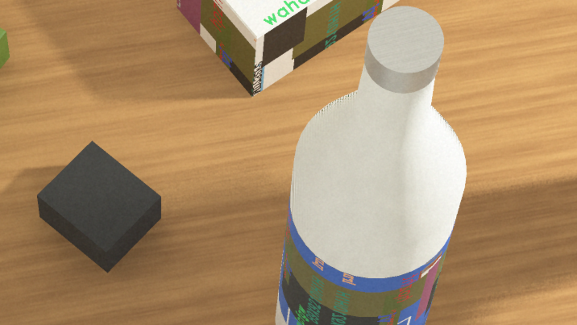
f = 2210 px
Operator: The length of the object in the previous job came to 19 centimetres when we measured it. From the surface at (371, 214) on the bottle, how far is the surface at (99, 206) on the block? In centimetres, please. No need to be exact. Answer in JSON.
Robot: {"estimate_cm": 23}
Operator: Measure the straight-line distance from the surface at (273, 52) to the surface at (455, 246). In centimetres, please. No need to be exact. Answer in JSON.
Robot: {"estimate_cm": 14}
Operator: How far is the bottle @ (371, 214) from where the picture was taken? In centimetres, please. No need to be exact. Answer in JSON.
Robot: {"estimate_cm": 95}
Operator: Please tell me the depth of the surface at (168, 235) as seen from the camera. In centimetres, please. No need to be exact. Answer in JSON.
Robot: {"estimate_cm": 116}
